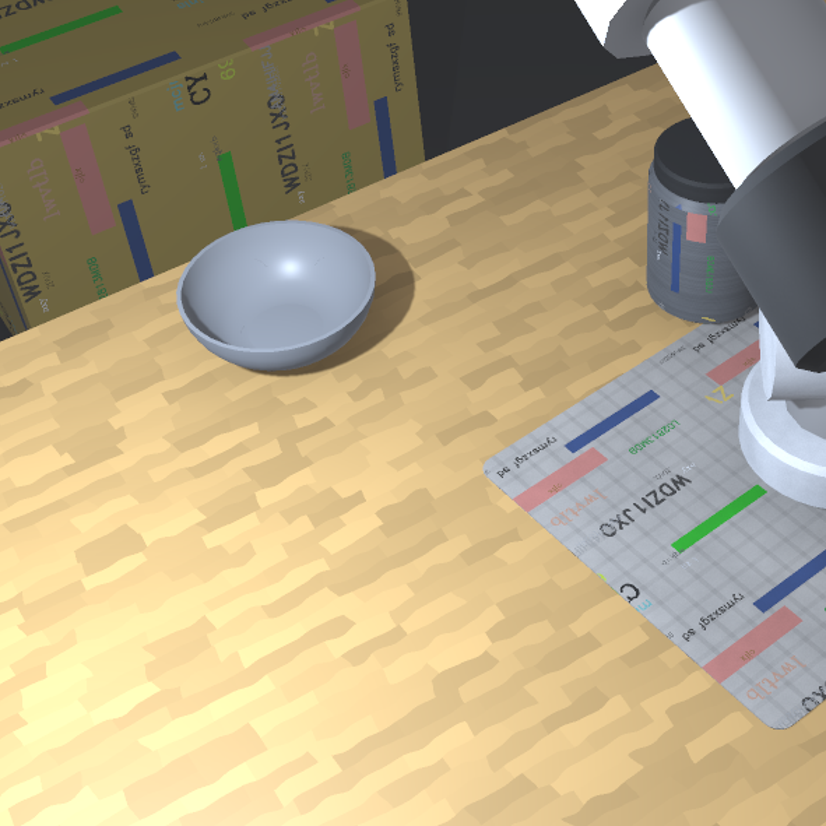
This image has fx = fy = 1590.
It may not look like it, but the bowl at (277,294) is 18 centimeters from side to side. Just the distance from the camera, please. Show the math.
Actual span: about 18.0 cm (your figure)
Opposite edges: (176, 295), (373, 295)
Span in the image = 373 - 176 = 197 px
Depth = focal length * actual span / span in the image = 1590 * 18.0 / 197 = 145.3 cm
